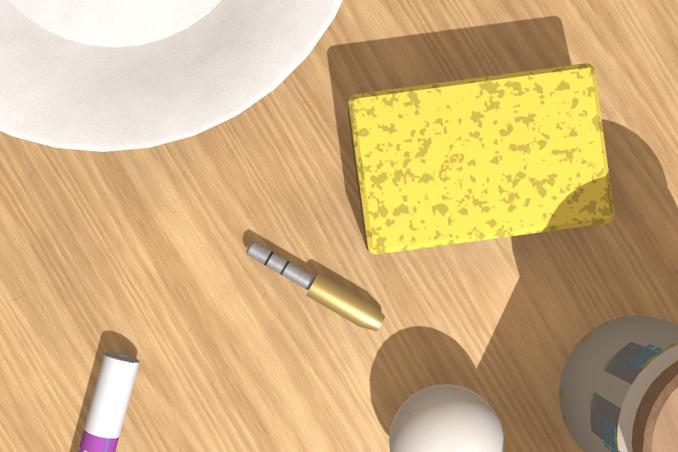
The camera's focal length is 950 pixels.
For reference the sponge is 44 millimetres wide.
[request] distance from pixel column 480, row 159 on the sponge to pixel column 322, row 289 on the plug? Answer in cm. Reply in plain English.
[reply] It comes to 5.9 centimeters.
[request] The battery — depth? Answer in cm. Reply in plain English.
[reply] The camera is 27.3 centimeters from the battery.
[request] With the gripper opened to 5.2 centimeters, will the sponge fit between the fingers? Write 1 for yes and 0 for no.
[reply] 1
